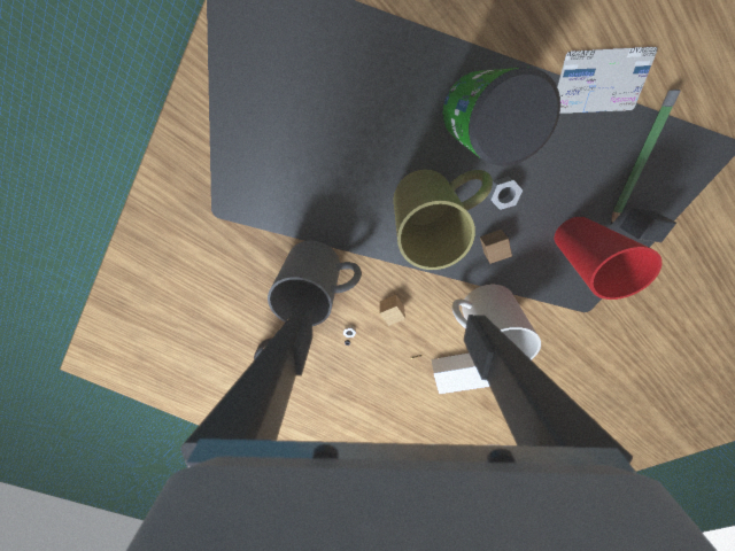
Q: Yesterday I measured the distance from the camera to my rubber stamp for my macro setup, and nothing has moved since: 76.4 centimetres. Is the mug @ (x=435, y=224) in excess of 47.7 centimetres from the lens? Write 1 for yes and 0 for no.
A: 0
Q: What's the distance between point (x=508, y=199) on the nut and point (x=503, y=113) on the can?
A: 16.9 centimetres
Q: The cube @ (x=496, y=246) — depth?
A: 38.1 centimetres
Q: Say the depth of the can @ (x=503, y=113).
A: 21.7 centimetres
